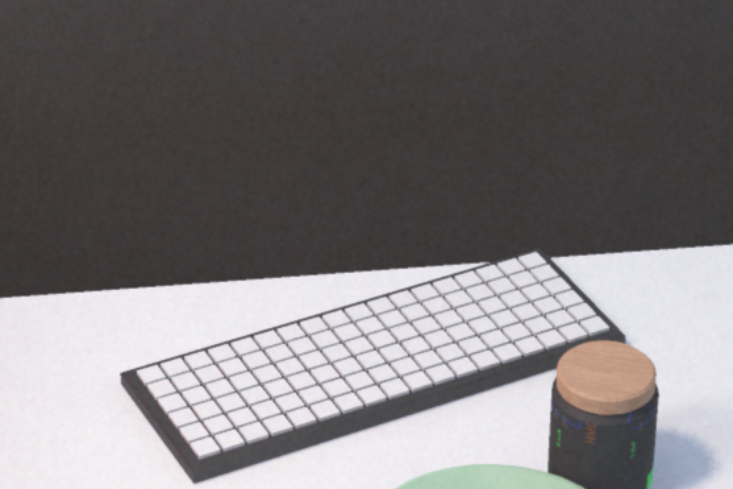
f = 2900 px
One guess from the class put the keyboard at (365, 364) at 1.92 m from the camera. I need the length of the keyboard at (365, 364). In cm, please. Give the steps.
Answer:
Depth: about 215.9 cm
Endpoints: (154, 429), (589, 298)
Apparent size = sqrt((589 - 154)^2 + (429 - 298)^2) = 454 px
True size = depth * apparent size / focal length = 215.9 * 454 / 2900 = 33.8 cm
